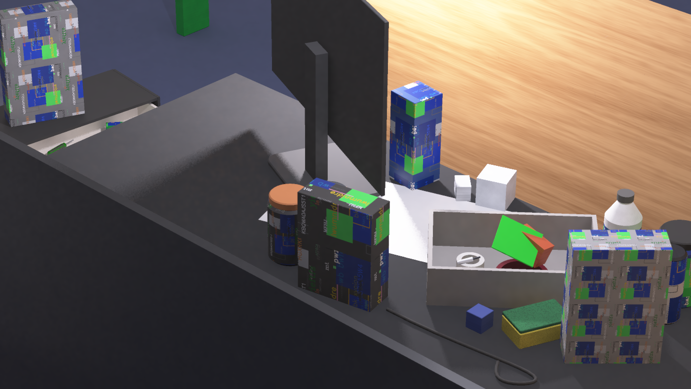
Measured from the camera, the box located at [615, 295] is 291 cm away.
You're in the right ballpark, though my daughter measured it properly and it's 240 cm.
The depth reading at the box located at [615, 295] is 240 cm.
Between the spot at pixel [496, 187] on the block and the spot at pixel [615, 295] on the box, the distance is 44 cm.
